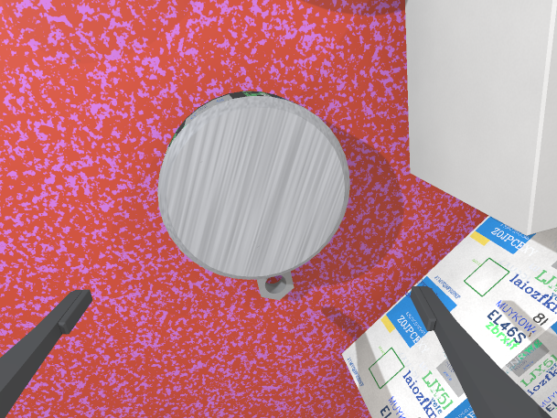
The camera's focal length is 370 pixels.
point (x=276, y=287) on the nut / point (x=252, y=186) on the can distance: 8 cm
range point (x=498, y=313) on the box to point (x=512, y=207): 8 cm
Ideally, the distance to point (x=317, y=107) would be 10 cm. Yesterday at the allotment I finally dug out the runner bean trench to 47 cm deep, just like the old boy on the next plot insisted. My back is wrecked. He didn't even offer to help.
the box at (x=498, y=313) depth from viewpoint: 19 cm
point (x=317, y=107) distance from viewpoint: 19 cm
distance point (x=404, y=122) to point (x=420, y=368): 13 cm
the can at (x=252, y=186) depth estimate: 16 cm
